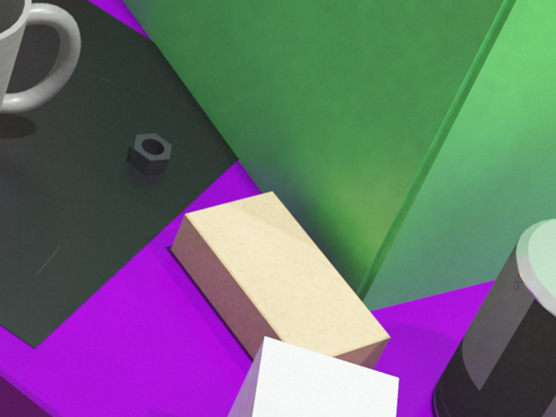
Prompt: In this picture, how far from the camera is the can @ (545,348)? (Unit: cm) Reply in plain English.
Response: Maybe 85.2 cm.

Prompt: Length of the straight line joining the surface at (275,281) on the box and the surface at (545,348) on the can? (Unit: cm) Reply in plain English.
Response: I get 14 cm.

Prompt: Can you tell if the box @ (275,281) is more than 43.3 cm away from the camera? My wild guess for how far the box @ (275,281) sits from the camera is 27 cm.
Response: yep

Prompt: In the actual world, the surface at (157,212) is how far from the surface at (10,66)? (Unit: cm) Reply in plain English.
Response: I'd say 11.9 cm.

